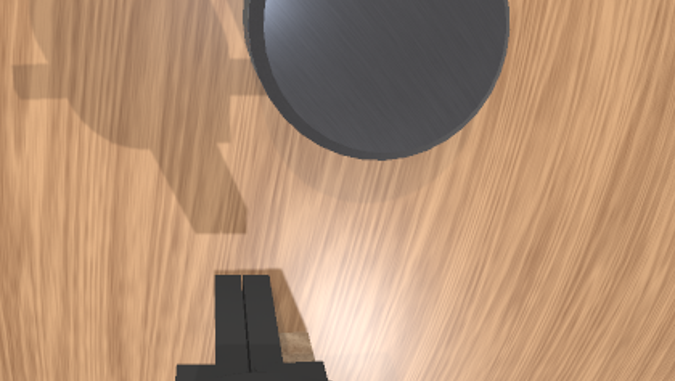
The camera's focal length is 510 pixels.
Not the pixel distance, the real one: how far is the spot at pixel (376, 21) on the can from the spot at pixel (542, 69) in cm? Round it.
Between the spot at pixel (376, 21) on the can and the spot at pixel (542, 69), the distance is 10 cm.
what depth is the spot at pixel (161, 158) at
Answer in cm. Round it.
In camera coordinates, the spot at pixel (161, 158) has a depth of 18 cm.
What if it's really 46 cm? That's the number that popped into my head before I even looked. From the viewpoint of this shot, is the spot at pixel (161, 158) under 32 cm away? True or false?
True.
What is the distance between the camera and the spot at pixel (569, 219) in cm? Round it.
In camera coordinates, the spot at pixel (569, 219) has a depth of 24 cm.
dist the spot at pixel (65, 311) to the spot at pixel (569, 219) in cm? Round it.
The straight-line distance between the spot at pixel (65, 311) and the spot at pixel (569, 219) is 24 cm.
